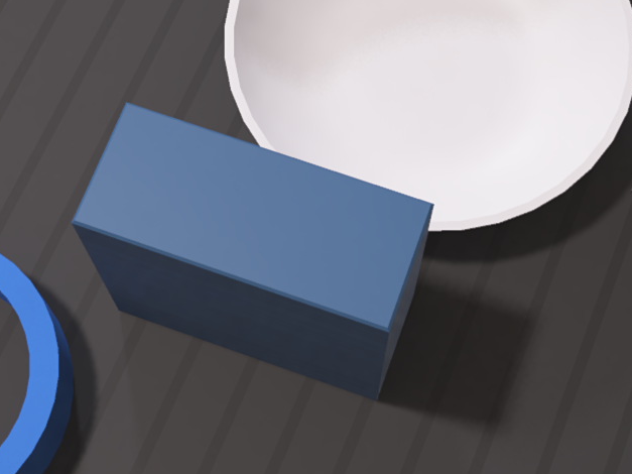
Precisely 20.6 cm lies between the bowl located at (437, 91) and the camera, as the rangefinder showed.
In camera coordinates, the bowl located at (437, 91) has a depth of 20.6 cm.
